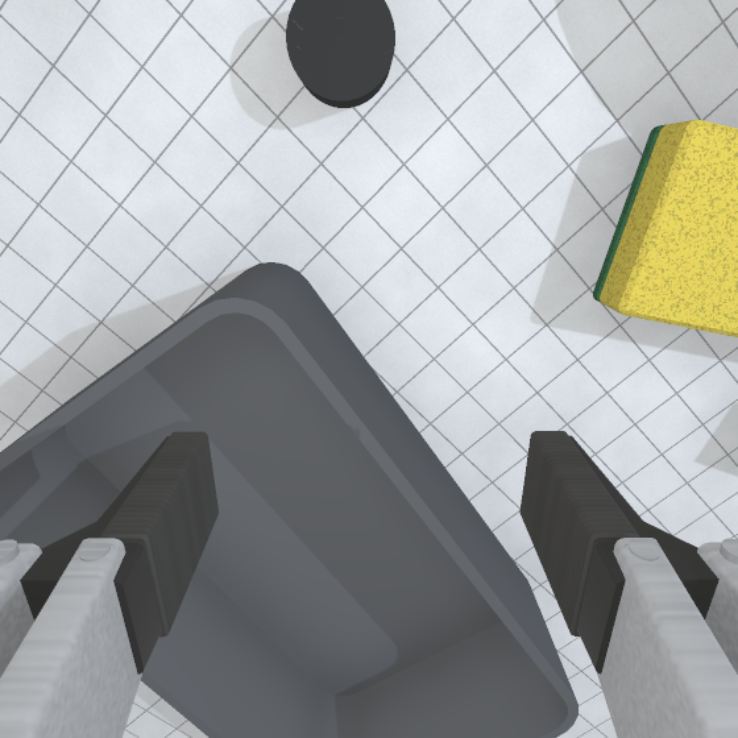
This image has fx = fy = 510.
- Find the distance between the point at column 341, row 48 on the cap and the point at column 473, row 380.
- 14.1 centimetres.
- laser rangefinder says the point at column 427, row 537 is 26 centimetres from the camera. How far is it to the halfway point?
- 13 centimetres.
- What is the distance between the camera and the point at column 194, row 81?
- 18.9 centimetres.
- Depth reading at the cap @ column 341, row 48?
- 16.7 centimetres.
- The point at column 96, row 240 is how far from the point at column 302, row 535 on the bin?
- 16.6 centimetres.
